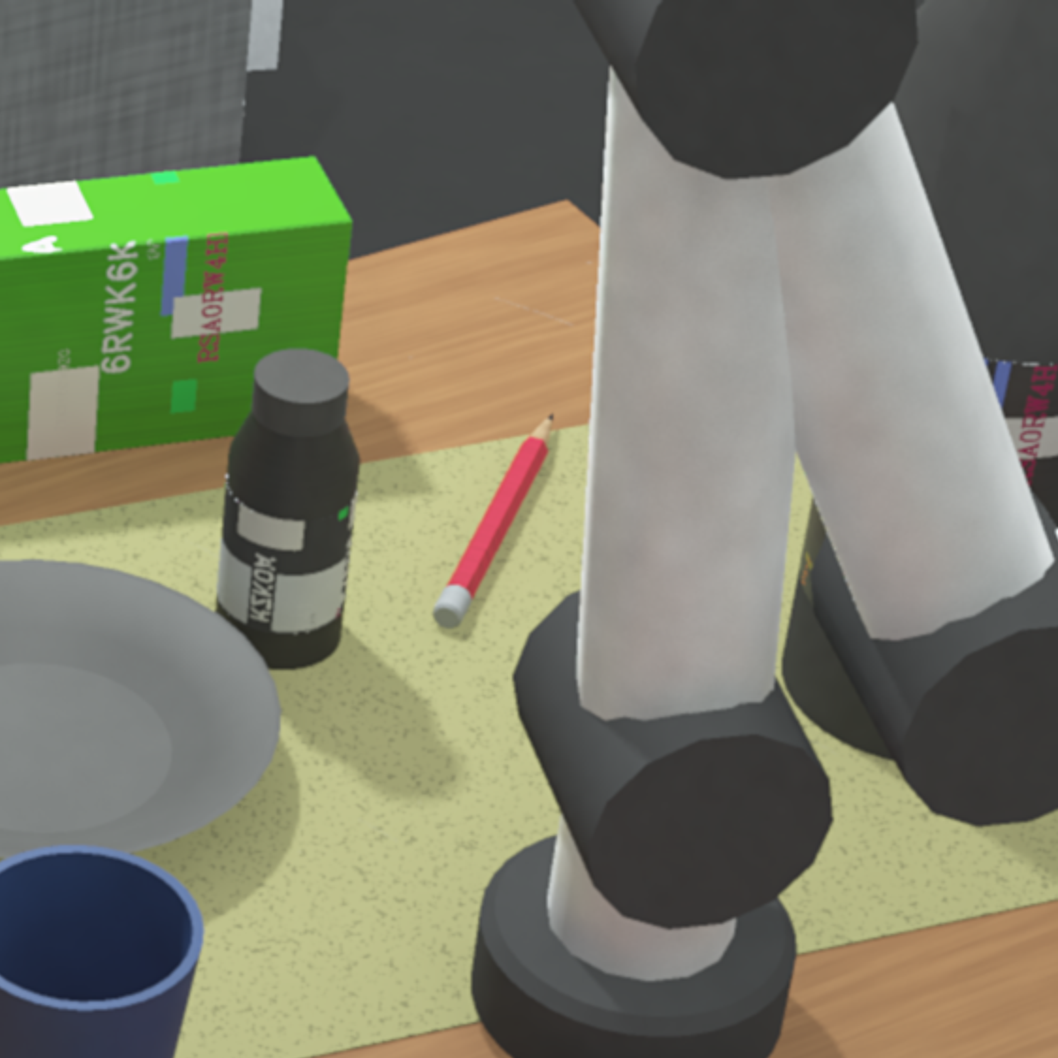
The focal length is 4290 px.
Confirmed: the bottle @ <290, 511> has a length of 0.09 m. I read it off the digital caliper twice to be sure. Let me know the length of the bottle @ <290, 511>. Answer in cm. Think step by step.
Real span ≈ 9.0 cm (your figure)
Answer: 9.0 cm
